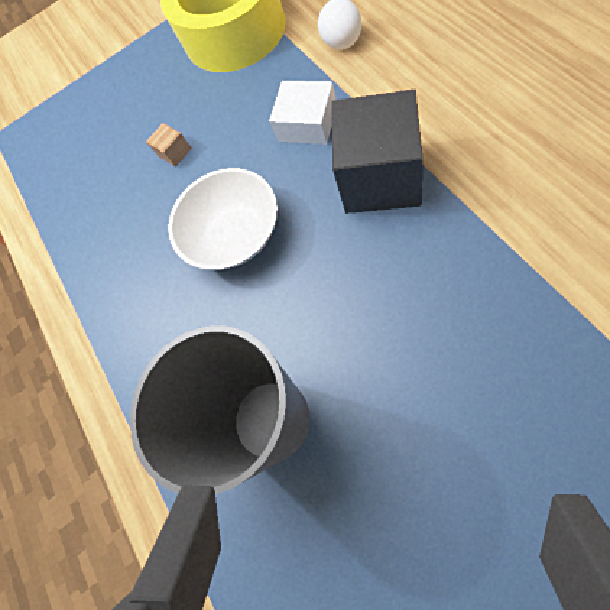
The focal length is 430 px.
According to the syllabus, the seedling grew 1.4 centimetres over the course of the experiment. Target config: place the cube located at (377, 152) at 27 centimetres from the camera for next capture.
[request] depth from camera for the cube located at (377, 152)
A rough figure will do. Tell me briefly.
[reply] The cube located at (377, 152) has a depth from the camera of 28 centimetres.
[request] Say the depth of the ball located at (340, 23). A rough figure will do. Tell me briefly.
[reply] The distance between the lens and the ball located at (340, 23) is 37 centimetres.
